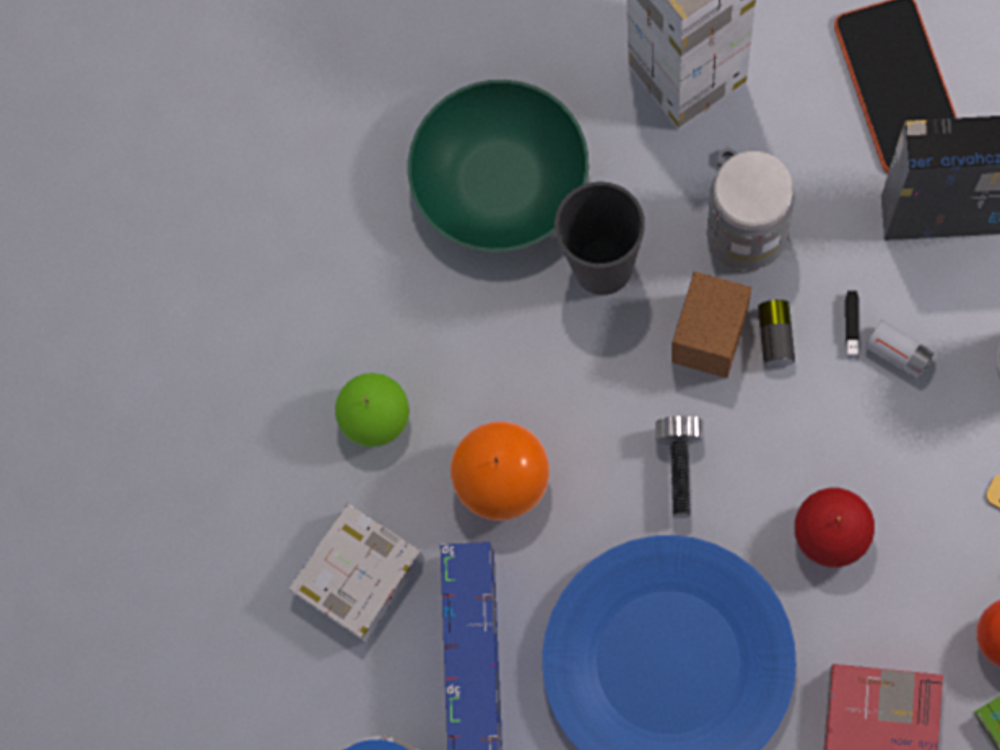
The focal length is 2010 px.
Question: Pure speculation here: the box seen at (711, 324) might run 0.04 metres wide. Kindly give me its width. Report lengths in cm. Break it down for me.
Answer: Depth: about 158.7 cm
Opposite edges: (680, 315), (740, 333)
Apparent size = sqrt((740 - 680)^2 + (333 - 315)^2) = 63 px
Real size = depth * apparent size / focal length = 158.7 * 63 / 2010 = 5.0 cm
